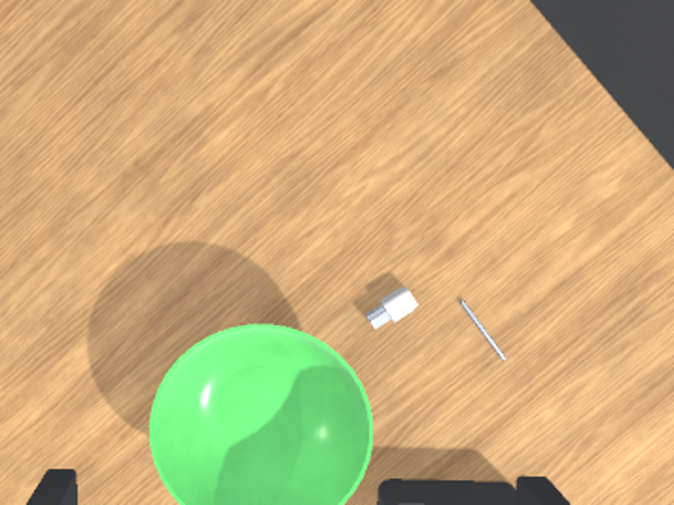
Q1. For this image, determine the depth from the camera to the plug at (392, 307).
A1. 45.4 cm

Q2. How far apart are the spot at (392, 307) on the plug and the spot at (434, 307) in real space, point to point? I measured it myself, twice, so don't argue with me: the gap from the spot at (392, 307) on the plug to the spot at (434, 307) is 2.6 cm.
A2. 2.6 cm

